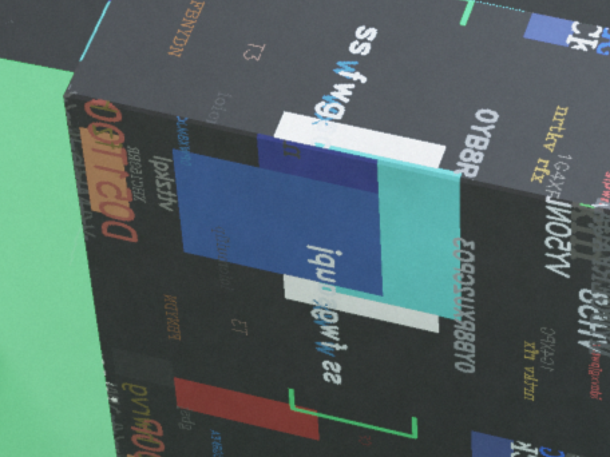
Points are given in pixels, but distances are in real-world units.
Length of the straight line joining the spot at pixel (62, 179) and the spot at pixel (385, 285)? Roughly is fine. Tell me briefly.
approx 27 centimeters
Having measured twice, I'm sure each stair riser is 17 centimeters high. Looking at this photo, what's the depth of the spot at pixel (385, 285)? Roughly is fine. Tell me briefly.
Maybe 86 centimeters.
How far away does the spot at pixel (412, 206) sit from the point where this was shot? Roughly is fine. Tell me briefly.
The camera is 83 centimeters from the spot at pixel (412, 206).
